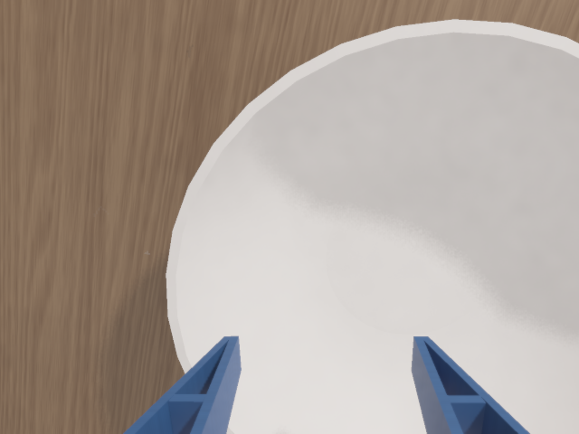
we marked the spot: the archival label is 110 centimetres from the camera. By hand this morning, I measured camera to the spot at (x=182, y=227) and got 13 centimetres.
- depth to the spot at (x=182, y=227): 13 centimetres
